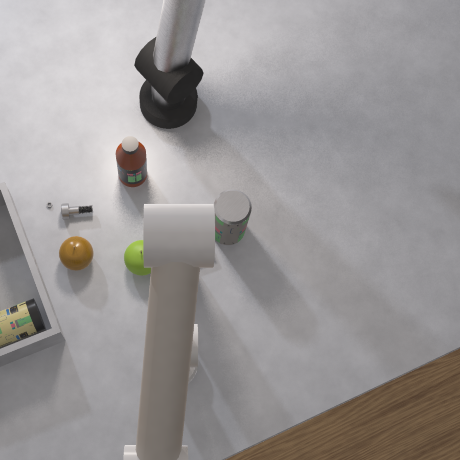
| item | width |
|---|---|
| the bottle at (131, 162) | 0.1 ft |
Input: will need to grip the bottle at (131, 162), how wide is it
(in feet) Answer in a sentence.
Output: No need to estimate: it's 0.1 ft.
